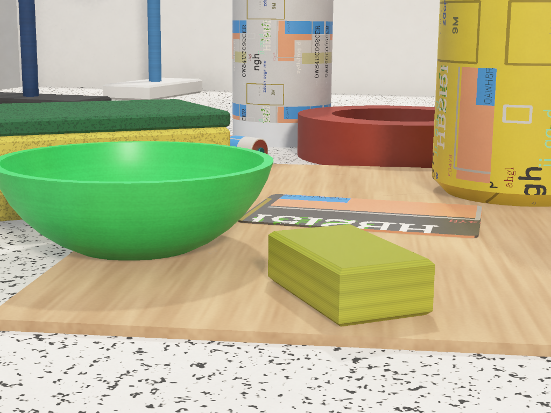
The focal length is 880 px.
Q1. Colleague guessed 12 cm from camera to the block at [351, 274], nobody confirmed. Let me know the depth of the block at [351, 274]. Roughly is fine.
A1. 21 cm

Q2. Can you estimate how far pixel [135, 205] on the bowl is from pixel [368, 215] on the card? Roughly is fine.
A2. 12 cm

